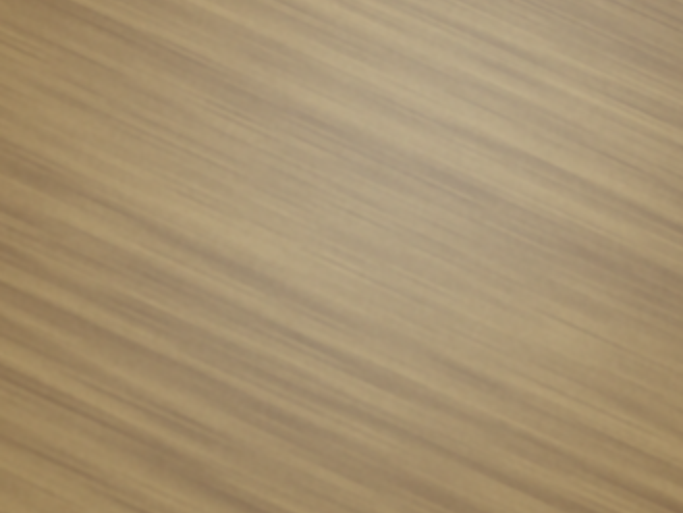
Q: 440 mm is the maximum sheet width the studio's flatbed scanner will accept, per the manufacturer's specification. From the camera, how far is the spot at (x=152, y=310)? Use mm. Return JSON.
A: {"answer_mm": 217}
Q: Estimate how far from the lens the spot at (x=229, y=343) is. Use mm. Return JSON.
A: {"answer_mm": 218}
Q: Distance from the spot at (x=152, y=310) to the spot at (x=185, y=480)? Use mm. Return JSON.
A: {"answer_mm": 28}
